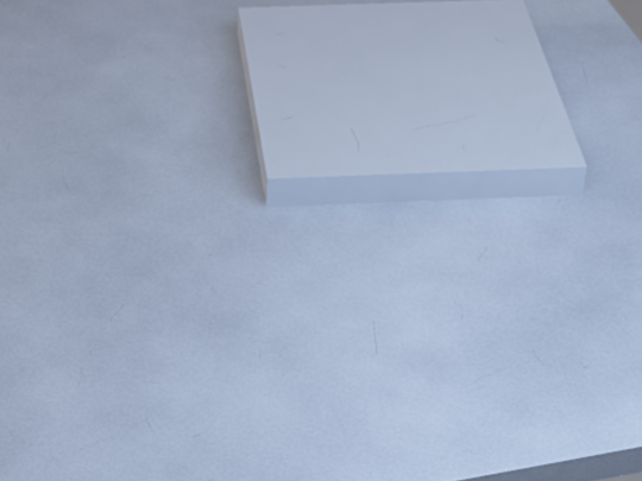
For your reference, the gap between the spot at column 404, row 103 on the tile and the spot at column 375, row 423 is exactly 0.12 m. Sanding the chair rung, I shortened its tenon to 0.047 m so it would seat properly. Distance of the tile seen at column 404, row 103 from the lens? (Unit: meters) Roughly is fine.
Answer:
0.55 m
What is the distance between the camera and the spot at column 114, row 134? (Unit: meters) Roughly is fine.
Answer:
0.55 m
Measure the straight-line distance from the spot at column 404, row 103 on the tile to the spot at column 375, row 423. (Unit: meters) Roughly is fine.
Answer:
0.12 m
